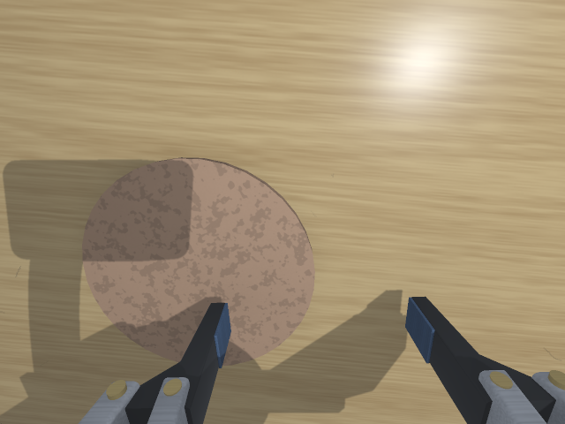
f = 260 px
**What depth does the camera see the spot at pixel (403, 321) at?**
About 121 mm

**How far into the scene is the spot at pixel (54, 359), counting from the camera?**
About 136 mm

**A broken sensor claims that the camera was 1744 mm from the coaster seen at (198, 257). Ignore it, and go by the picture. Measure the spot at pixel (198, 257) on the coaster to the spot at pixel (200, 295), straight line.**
About 19 mm

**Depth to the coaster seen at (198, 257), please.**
About 110 mm

